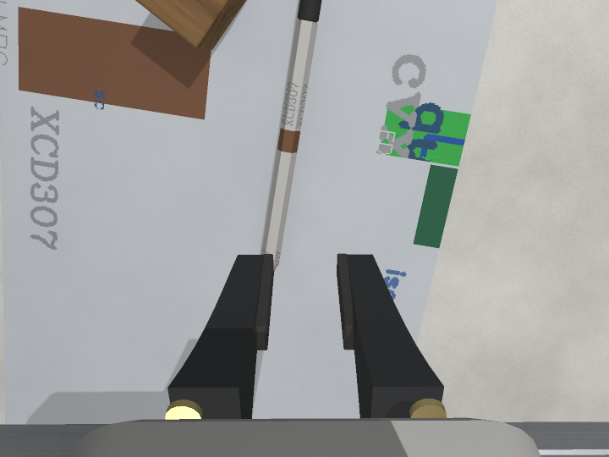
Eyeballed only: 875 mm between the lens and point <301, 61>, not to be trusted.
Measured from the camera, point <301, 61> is 235 mm away.
